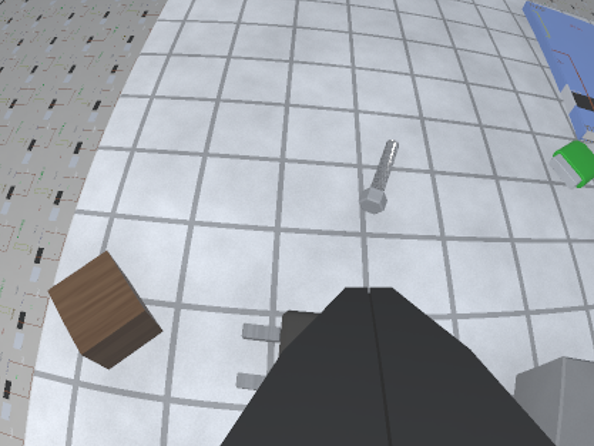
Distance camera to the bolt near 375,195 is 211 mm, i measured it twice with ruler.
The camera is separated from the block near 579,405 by 132 mm.
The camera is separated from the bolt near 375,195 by 211 mm.
